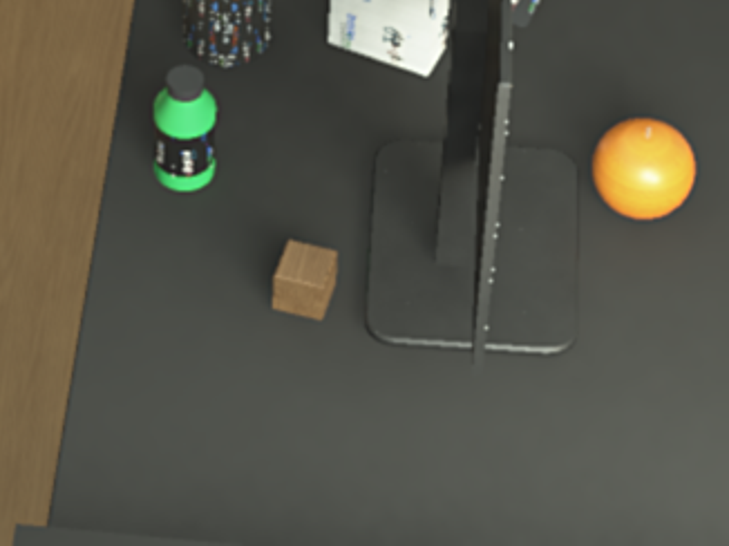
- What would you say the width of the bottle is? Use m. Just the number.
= 0.05
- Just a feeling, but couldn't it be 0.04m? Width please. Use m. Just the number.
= 0.05
